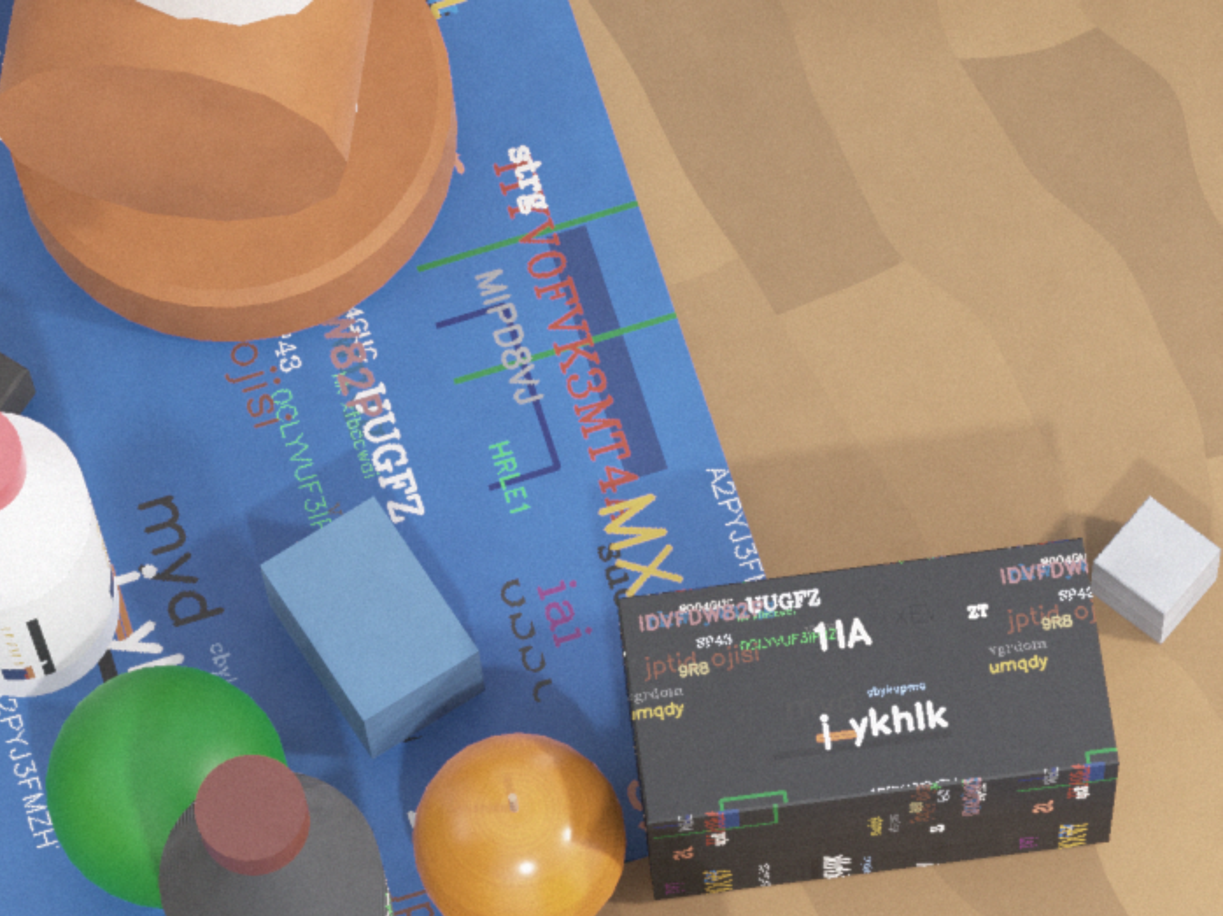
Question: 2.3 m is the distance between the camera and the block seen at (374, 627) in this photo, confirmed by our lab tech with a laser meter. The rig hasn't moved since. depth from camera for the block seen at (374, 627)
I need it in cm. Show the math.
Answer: Distance ≈ 230.0 cm (as stated)
No estimate is needed, so the answer is 230.0 cm.
